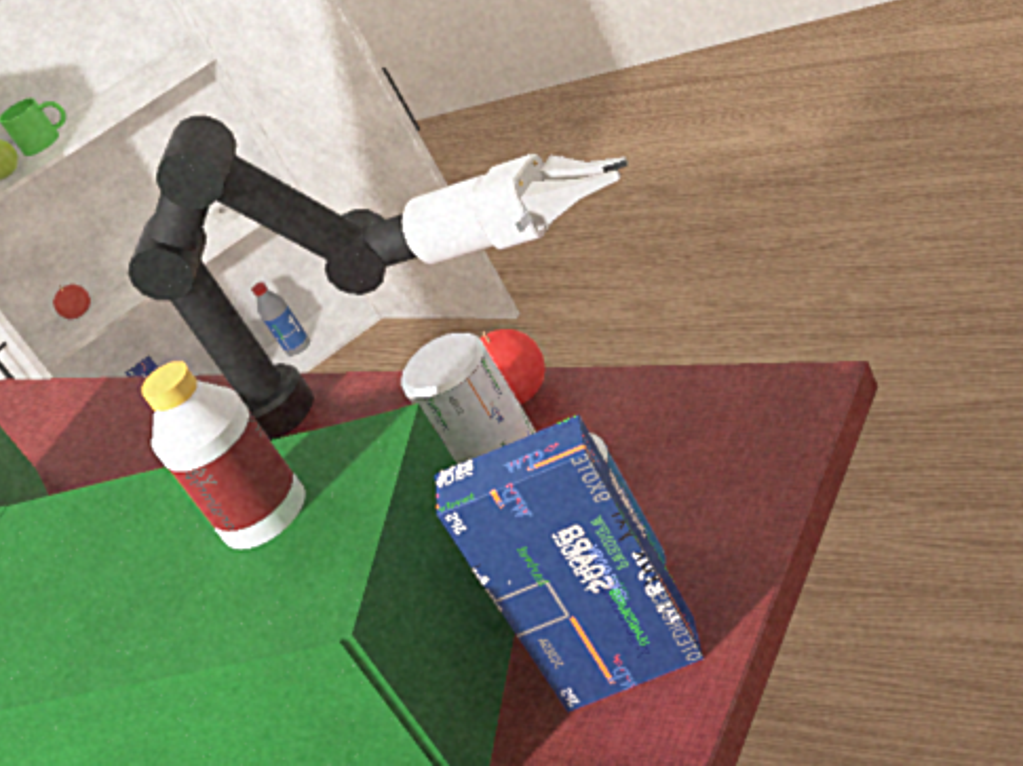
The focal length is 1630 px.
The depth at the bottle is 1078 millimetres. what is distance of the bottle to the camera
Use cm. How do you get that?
Depth ~ 107.8 cm (as stated)
Answer: 107.8 cm
